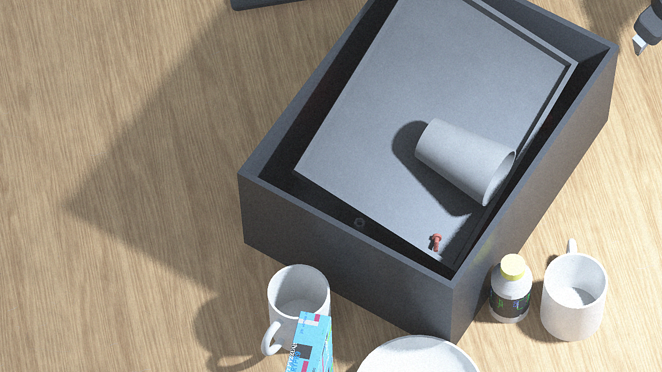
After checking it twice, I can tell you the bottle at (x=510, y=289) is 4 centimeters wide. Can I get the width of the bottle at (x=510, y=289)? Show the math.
Real span ≈ 4.0 cm (given)
There's nothing to calculate: the width is 4.0 cm.
